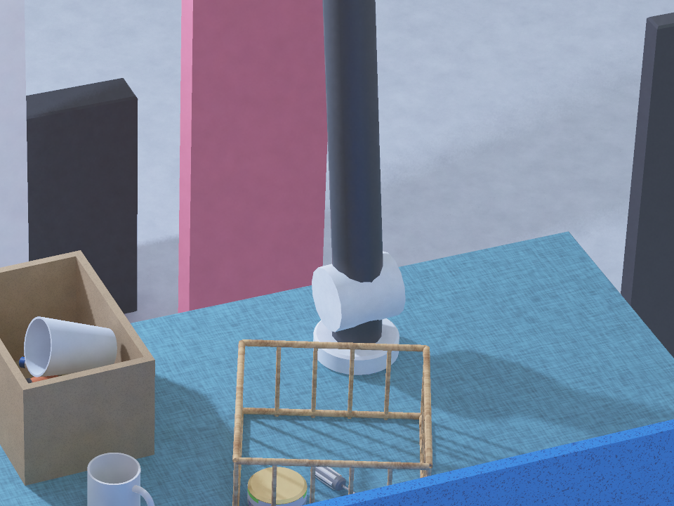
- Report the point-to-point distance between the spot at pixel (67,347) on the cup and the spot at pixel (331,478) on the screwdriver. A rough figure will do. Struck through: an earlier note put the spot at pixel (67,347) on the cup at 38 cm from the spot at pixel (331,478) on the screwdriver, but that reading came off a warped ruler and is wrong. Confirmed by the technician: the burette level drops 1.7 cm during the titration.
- 42 cm
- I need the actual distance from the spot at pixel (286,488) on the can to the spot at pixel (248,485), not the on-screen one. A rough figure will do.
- 5 cm
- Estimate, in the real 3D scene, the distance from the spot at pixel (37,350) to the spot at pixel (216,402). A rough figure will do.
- 30 cm
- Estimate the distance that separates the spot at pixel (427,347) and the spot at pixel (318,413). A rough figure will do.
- 20 cm
